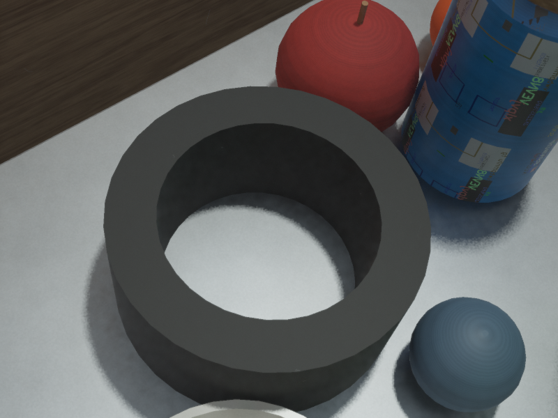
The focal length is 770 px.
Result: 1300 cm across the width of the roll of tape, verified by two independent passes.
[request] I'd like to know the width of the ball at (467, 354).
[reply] 3.8 cm
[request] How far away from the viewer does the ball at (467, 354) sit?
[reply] It's roughly 25 cm from the lens.
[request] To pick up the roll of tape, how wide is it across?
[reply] 1300 cm can't be right. It looks like about 10.6 cm.
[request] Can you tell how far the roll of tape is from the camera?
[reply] 29.7 cm from the camera.
